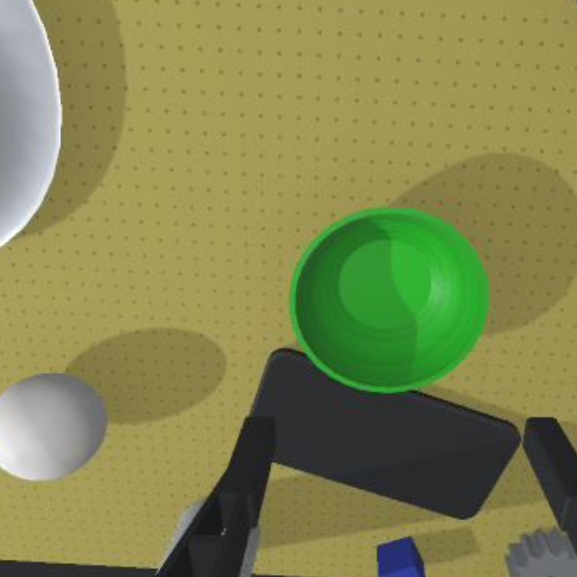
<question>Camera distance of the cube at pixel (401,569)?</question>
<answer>Approx. 300 millimeters</answer>
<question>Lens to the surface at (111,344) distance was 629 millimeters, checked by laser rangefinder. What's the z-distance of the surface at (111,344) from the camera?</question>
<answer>629 millimeters</answer>
